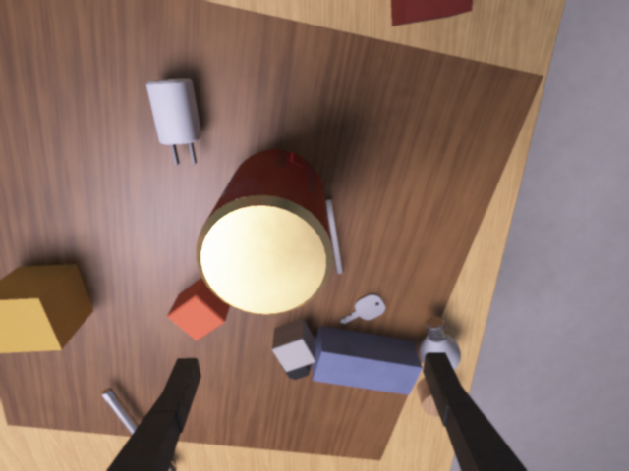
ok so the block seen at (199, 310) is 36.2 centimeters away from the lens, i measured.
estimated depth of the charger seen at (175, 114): 28.9 centimeters
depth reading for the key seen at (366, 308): 41.2 centimeters
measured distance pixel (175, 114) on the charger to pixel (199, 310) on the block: 18.5 centimeters
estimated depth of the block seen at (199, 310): 36.2 centimeters
